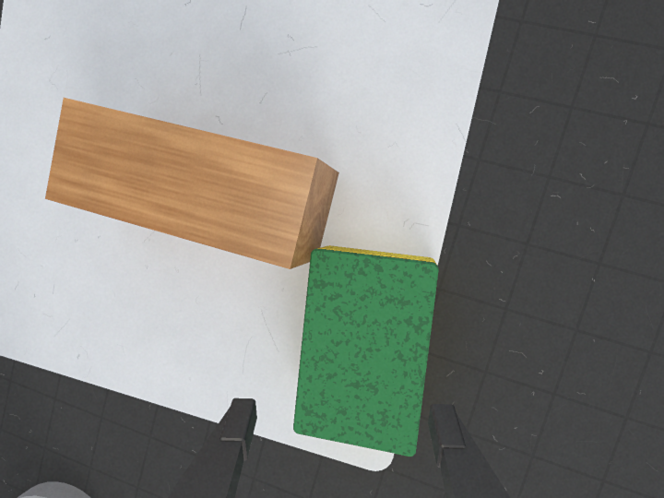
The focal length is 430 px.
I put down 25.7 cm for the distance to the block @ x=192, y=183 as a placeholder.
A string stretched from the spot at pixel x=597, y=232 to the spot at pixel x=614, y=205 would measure 1.8 cm.
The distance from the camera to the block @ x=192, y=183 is 22.4 cm.
